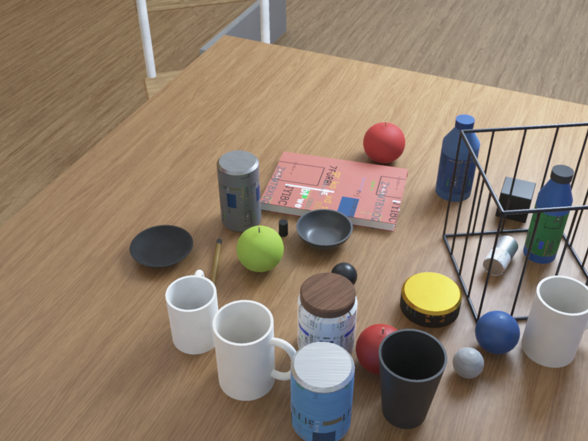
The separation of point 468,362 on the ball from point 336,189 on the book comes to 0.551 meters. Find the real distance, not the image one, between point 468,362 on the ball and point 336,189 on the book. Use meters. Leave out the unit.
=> 0.551
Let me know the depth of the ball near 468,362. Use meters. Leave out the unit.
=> 1.226
